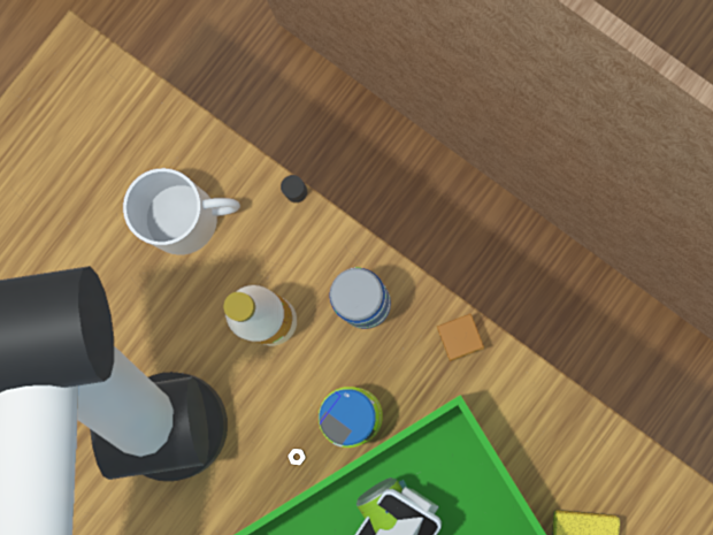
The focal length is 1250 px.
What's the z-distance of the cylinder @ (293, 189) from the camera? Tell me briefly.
1.48 m, roughly.
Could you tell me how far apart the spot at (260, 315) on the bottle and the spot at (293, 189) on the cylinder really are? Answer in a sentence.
I get 0.21 m.
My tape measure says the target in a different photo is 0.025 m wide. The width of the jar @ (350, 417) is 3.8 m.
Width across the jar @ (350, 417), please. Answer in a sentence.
It looks closer to 0.07 m, so I'd double-check that 3.8 m.
